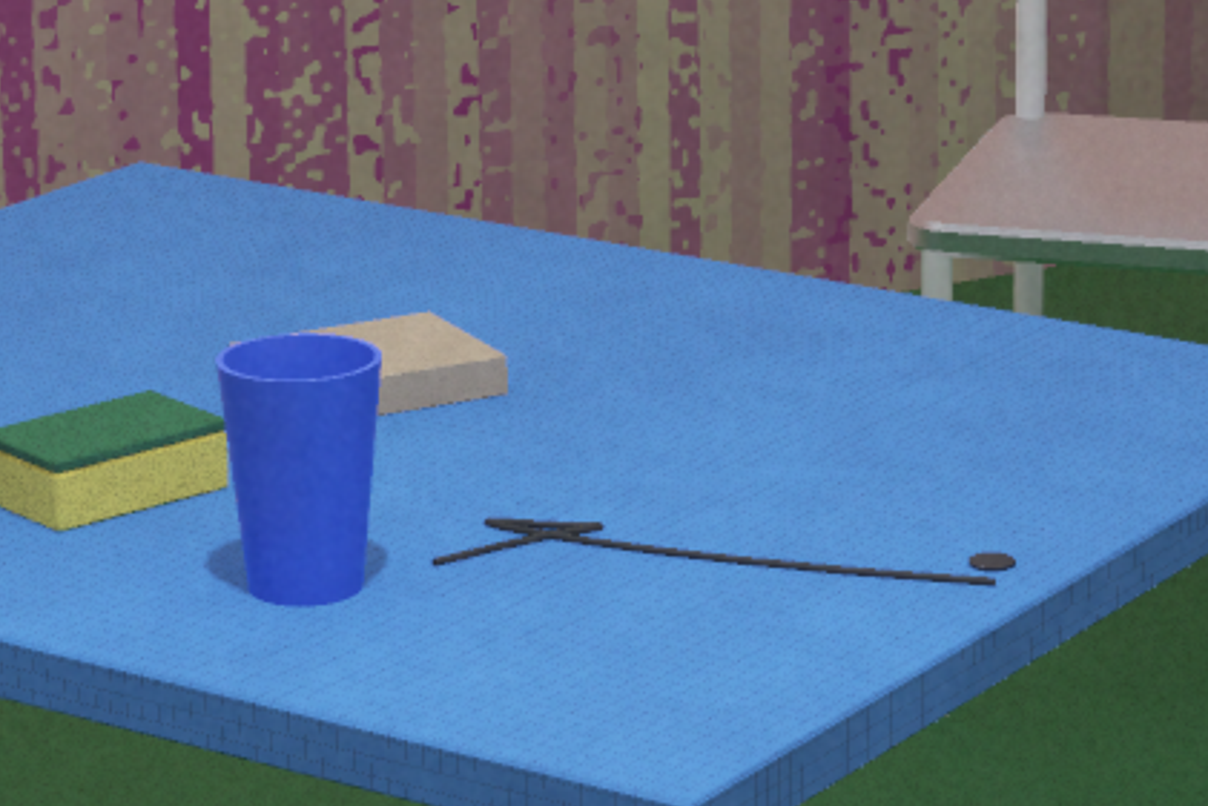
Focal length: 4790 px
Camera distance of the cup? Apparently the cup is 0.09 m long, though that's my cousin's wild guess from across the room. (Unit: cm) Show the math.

Real span ≈ 12.4 cm
Endpoints: (298, 334), (298, 603)
Span in pixels = 603 - 334 = 269 px
Distance = focal length · real span / span in pixels = 4790 · 12.4 / 269 = 220.8 cm
